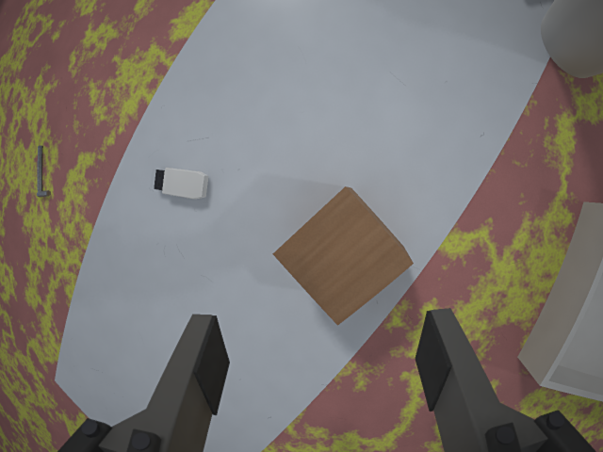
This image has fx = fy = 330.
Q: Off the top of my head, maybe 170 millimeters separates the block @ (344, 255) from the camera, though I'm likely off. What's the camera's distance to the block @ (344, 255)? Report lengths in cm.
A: 14.9 centimetres
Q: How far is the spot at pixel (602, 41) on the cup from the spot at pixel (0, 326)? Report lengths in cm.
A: 65.9 centimetres
